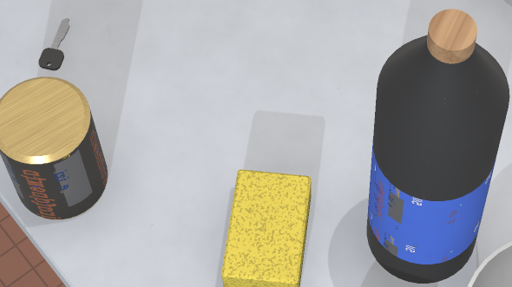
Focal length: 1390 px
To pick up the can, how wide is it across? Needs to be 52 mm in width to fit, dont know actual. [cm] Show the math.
Distance from the camera ≈ 104.7 cm
Opposite edges: (4, 163), (96, 133)
Size in the image = √((96 − 4)² + (163 − 133)²) = 97 px
True size = distance from the camera × size in the image / focal length = 104.7 × 97 / 1390 = 7.3 cm
